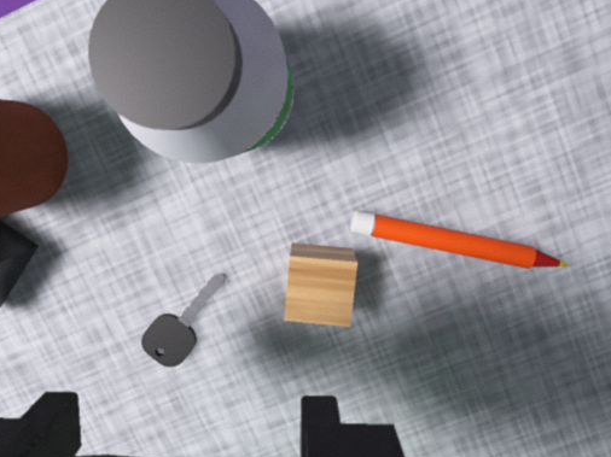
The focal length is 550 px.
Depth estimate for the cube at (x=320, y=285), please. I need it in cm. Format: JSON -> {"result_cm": 20.9}
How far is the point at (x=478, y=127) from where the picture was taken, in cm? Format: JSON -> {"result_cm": 22.3}
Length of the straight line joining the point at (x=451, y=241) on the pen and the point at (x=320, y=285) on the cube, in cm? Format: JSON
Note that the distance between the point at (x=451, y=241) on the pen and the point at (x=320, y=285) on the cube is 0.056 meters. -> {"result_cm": 5.6}
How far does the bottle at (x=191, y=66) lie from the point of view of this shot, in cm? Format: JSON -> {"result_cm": 10.9}
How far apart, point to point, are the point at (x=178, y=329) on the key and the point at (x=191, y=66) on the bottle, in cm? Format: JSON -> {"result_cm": 14.9}
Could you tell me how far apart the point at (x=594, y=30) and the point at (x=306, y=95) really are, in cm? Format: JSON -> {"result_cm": 11.3}
